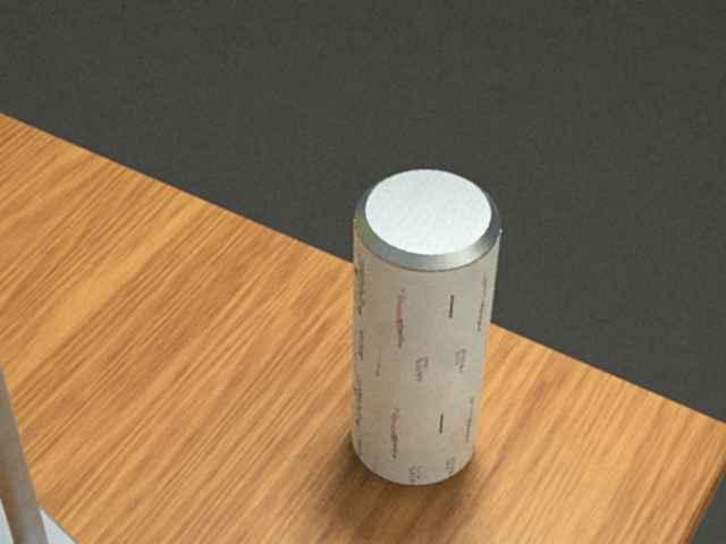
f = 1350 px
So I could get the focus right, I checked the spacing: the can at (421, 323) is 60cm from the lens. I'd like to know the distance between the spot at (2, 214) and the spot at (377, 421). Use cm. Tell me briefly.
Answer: Straight line: 30.6cm.
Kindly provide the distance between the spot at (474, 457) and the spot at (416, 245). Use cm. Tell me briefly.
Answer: 16.9cm
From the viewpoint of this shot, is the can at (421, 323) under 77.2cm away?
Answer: yes
